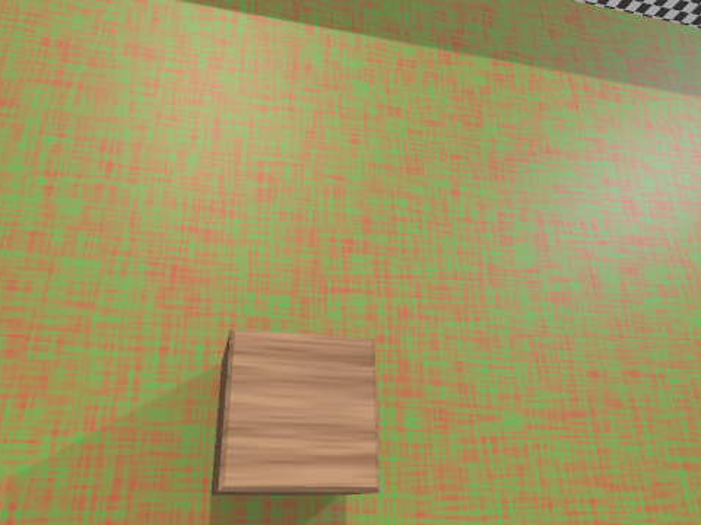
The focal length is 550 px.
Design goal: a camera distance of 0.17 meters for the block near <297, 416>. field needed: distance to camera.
0.143 meters.
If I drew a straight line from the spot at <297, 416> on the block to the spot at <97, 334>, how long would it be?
0.078 meters.
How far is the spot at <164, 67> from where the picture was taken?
0.224 meters.
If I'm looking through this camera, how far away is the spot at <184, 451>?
0.17 meters.
